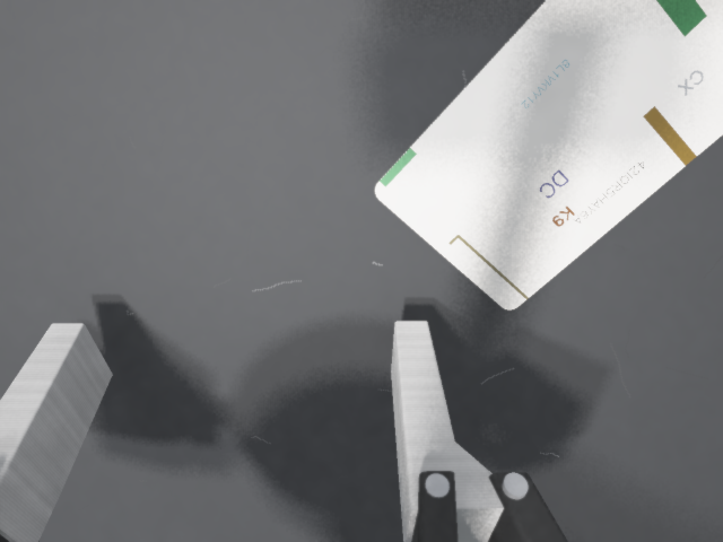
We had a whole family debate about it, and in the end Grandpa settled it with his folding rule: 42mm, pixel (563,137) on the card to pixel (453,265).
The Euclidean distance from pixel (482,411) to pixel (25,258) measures 142mm.
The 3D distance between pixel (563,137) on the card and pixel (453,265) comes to 42mm.
